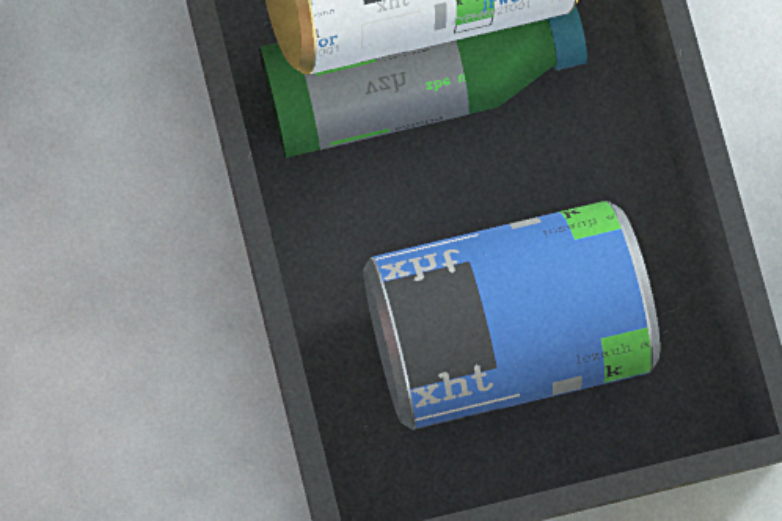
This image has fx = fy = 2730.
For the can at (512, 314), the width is 72 millimeters.
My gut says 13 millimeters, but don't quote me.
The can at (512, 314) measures 72 millimeters across.
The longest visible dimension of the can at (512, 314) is 112 millimeters.
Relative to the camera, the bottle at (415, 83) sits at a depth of 1152 millimeters.
